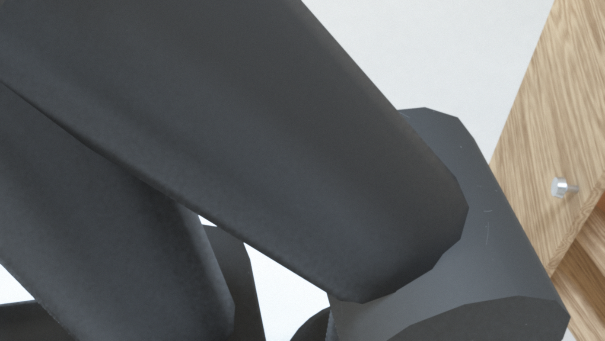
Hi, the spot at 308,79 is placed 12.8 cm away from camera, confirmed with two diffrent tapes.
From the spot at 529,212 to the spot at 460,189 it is 85.3 cm.
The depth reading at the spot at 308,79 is 12.8 cm.
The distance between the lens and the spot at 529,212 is 99.1 cm.
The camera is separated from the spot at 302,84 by 12.6 cm.
